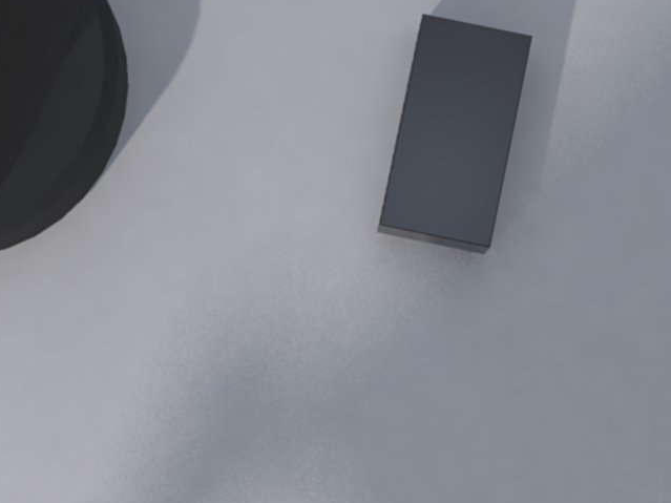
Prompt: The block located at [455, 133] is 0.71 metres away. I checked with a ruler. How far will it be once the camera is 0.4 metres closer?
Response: That comes to 0.31 metres.

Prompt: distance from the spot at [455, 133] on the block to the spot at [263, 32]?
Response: I get 0.1 metres.

